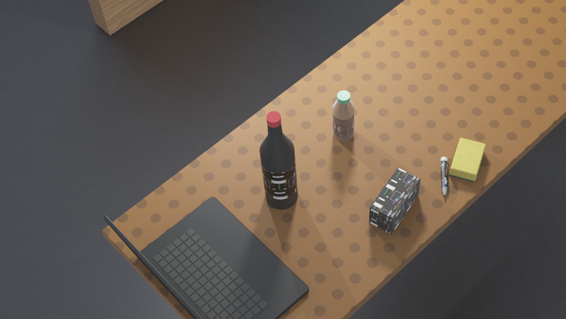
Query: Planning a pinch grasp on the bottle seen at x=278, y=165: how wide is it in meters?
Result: 0.07
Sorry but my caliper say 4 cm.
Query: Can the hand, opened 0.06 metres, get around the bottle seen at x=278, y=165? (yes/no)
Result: yes
